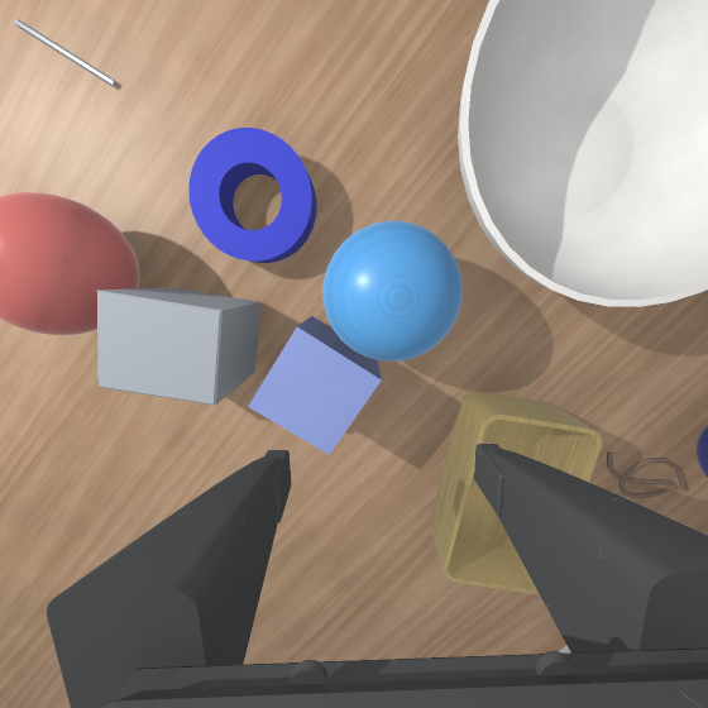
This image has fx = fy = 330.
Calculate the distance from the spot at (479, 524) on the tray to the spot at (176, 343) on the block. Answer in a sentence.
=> My estimate is 21.9 centimetres.
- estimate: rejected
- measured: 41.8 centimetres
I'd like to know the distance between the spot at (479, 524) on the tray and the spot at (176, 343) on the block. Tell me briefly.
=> From what you told me, 41.8 centimetres.
